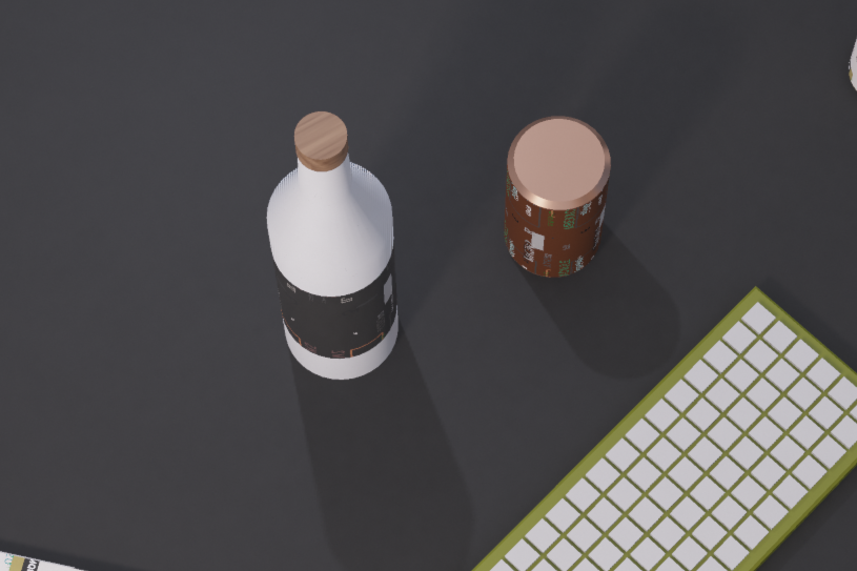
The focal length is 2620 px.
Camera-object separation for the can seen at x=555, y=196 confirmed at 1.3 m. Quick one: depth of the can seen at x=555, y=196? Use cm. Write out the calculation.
Depth ≈ 130.0 cm (from the question)
No estimate is needed, so the answer is 130.0 cm.
